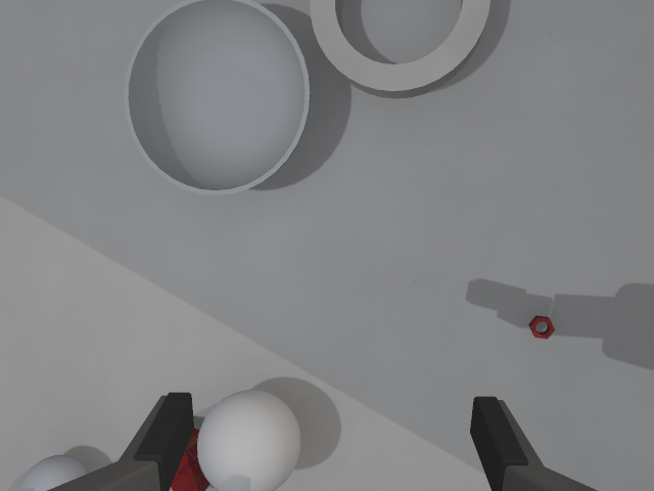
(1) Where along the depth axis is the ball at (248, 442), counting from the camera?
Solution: 307 millimetres
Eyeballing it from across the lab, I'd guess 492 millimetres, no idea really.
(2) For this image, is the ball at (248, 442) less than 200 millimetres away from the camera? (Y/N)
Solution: N
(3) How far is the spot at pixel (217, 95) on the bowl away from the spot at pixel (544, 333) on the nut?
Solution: 266 millimetres
